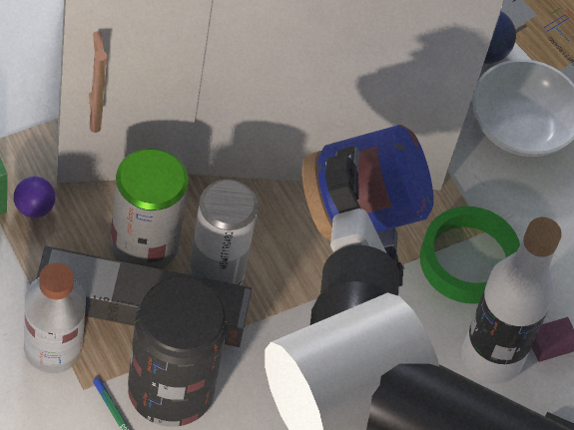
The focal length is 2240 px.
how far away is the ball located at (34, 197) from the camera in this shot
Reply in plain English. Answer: I'd say 2.11 m.
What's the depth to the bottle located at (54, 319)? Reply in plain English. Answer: 1.98 m or so.
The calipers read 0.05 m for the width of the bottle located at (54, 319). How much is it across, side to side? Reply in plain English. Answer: Based on your figure, 0.05 m.
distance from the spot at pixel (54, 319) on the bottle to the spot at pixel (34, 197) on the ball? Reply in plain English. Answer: 0.17 m
